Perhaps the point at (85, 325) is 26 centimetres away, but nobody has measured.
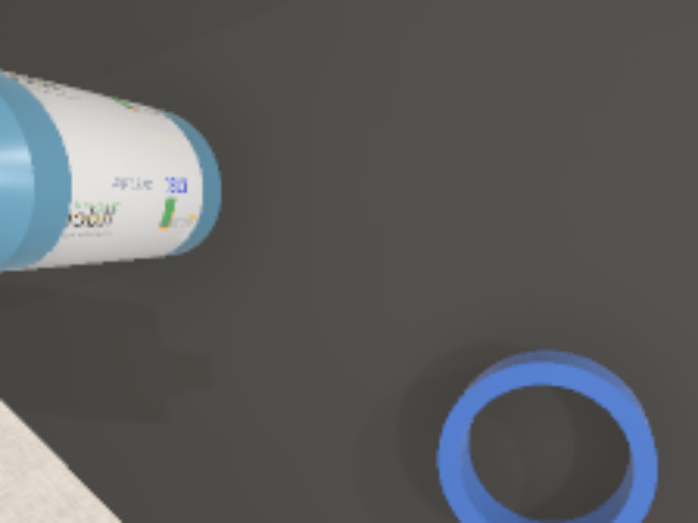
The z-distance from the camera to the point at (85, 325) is 35.5 centimetres.
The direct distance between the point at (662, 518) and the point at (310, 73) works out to 25.8 centimetres.
